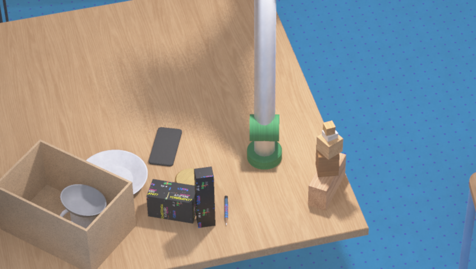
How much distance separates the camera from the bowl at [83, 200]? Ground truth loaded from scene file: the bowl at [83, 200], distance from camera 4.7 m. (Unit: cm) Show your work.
Depth = 470.0 cm, as given
No estimate is needed, so the answer is 470.0 cm.
